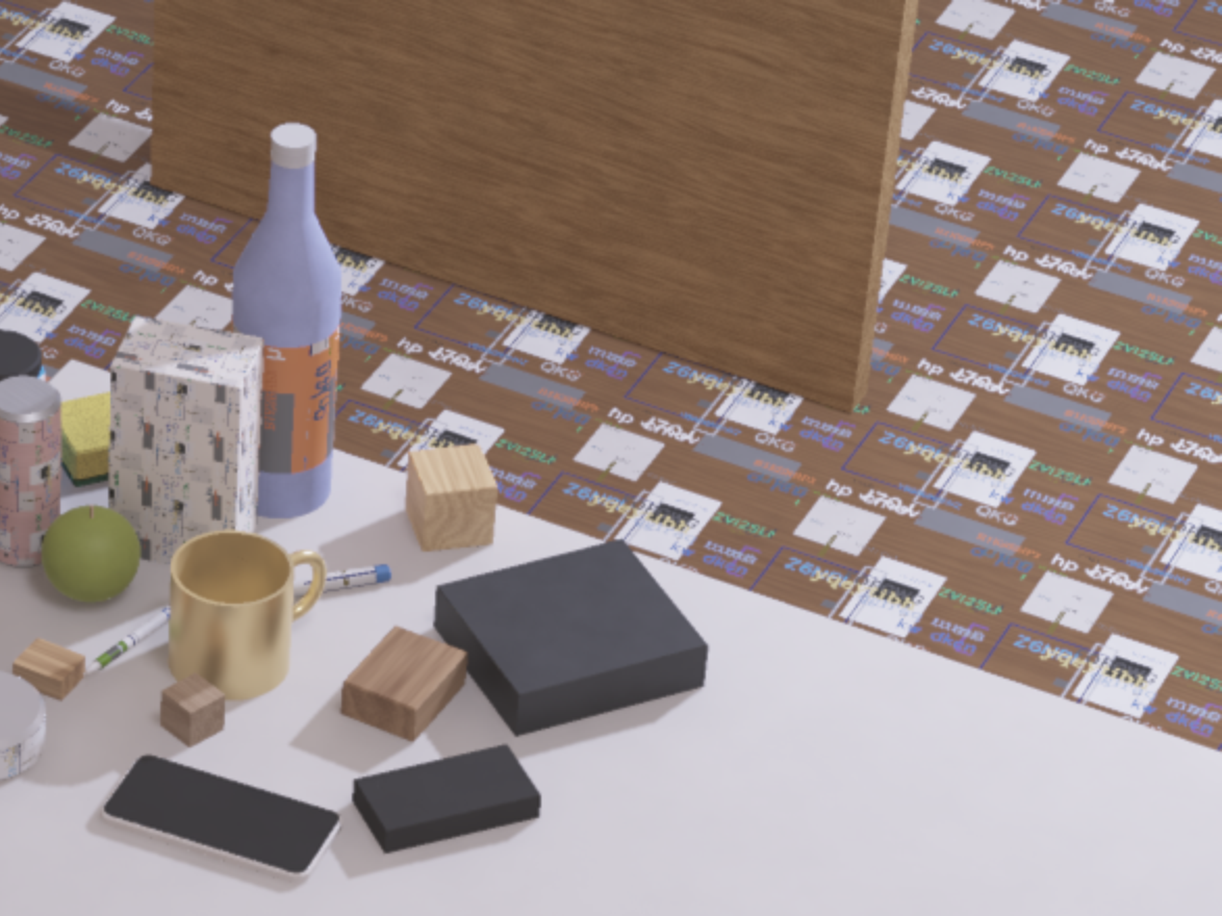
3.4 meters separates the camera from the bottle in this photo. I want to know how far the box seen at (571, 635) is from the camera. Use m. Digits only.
3.35

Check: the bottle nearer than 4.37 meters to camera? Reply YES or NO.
YES

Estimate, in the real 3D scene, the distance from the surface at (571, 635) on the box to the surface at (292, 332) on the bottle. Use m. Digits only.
0.28

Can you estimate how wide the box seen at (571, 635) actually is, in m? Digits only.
0.15

